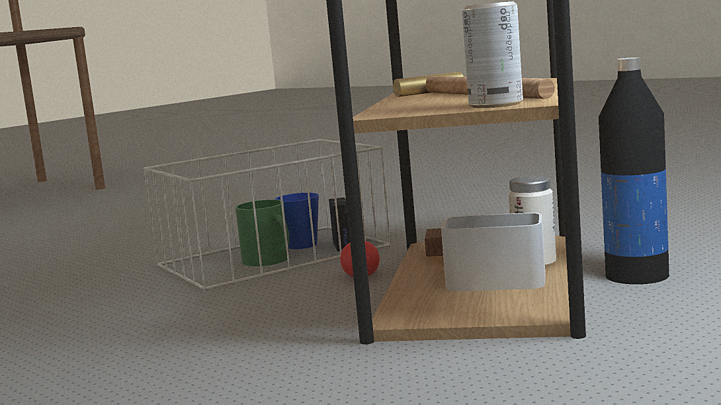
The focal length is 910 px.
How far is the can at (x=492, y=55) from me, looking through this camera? 107 cm
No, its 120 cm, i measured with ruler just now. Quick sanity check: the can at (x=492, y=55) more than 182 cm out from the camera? No
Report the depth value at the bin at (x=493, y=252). 139 cm
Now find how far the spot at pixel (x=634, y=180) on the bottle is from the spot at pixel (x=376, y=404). 58 cm
